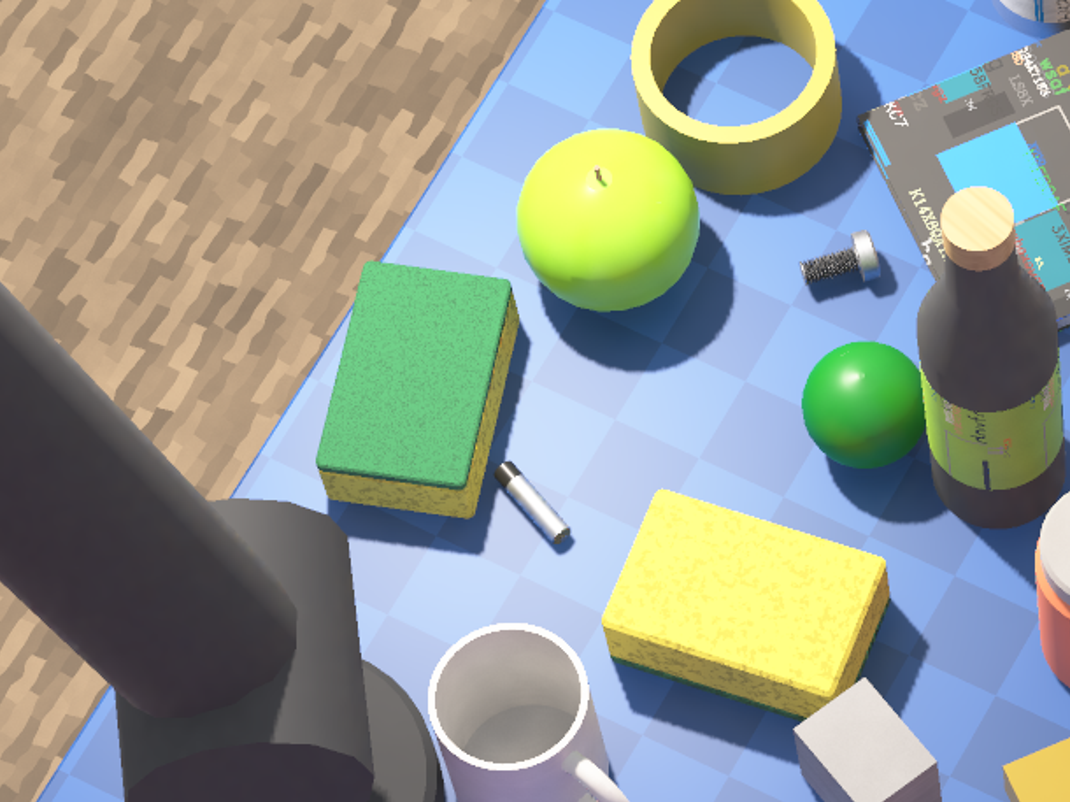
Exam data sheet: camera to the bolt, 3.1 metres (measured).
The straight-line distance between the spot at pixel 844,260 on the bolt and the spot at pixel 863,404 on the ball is 0.13 metres.
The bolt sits 3.1 metres from the camera.
